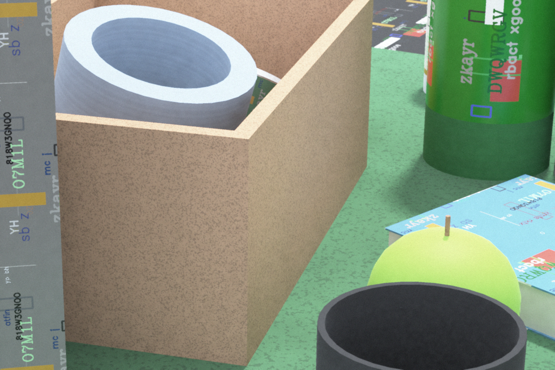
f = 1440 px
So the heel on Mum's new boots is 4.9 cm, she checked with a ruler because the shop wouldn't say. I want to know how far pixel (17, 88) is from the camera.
61.5 cm
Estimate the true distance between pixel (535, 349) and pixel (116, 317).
21.5 cm
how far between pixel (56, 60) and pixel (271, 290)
26.3 cm
